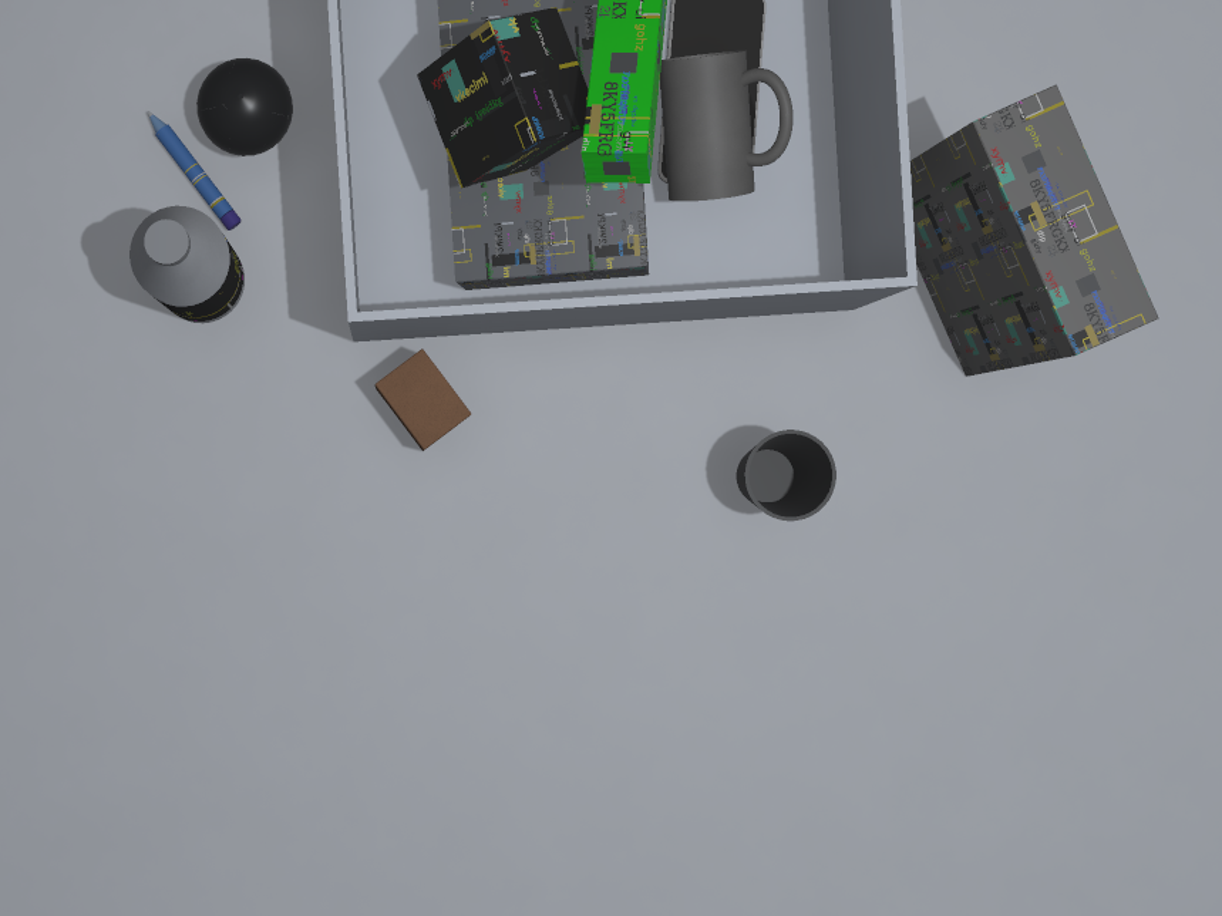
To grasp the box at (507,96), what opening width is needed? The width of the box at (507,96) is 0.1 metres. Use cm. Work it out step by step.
Physical span ≈ 10.0 cm (from the question)
So the width is 10.0 cm.
